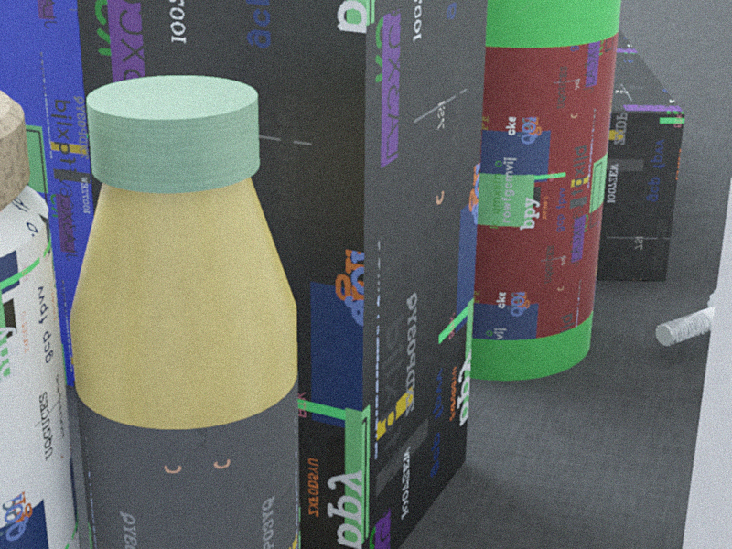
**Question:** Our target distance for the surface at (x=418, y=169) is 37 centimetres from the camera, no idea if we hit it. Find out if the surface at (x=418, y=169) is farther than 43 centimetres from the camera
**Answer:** no

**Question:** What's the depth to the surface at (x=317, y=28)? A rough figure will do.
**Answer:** 25 centimetres

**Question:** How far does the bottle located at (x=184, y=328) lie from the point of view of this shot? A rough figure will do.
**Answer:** 21 centimetres

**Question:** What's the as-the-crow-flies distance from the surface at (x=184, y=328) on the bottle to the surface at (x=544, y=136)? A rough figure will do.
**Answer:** 19 centimetres

